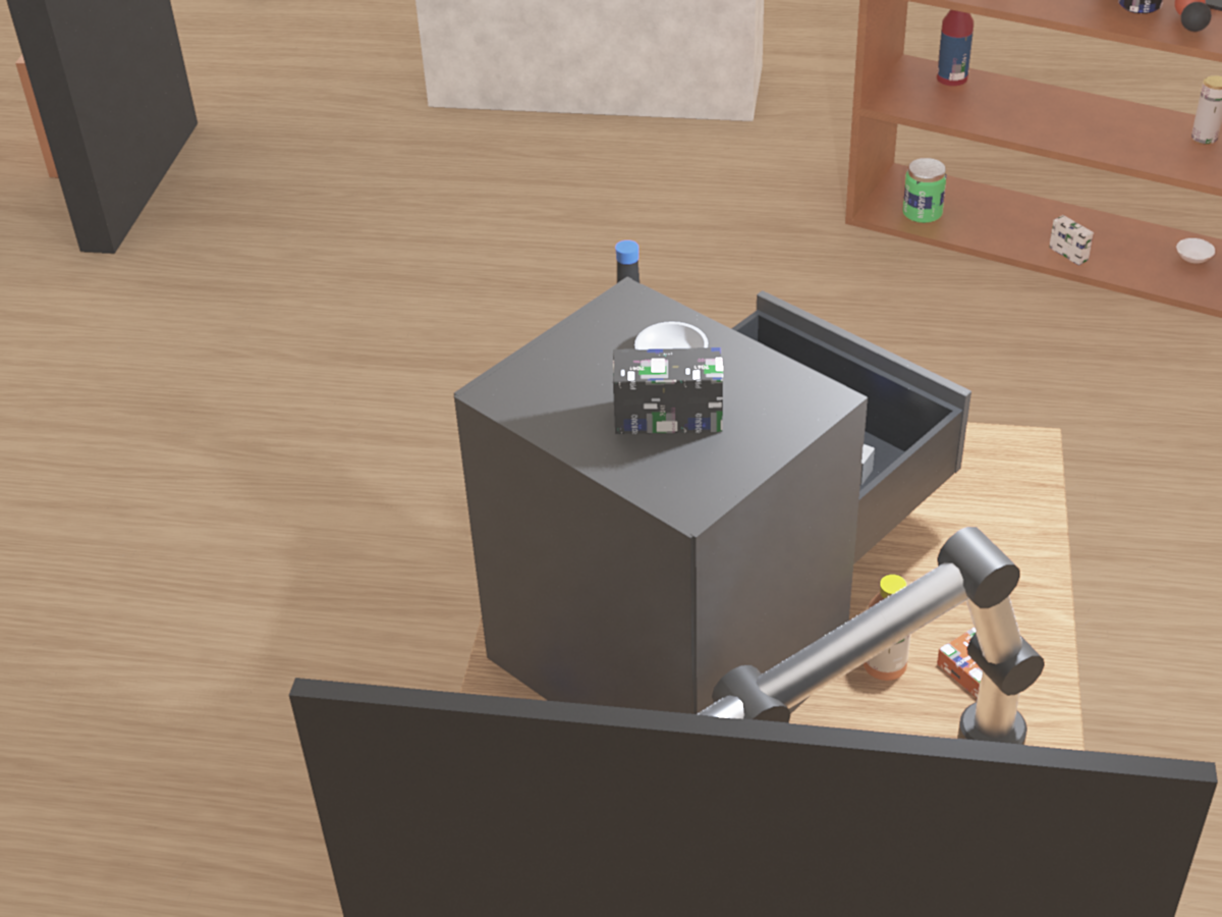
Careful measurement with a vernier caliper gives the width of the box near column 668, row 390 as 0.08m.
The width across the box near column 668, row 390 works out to 0.08m.
